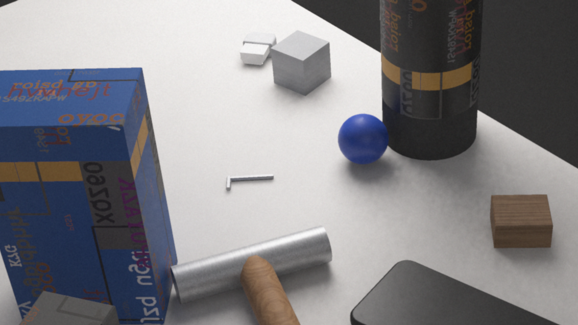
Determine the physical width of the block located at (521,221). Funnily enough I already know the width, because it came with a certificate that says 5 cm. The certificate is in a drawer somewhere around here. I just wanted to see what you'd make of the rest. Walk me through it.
True span: about 5.0 cm (your figure)
So the width is 5.0 cm.
